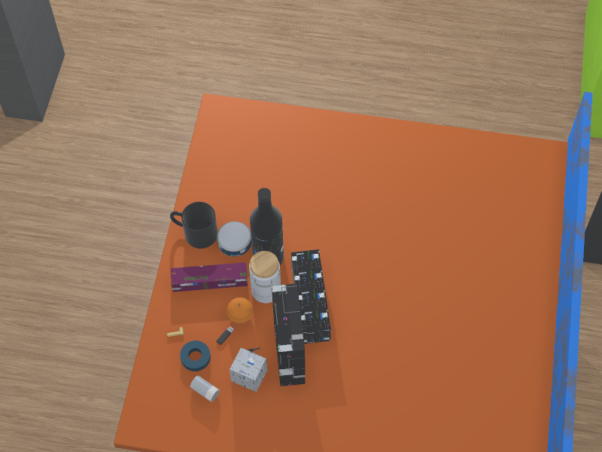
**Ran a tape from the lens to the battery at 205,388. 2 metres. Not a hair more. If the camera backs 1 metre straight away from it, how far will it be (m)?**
3

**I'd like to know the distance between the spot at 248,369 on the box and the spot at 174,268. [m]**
0.25

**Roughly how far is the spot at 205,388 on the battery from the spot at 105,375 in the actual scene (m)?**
0.84

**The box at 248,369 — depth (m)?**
1.98

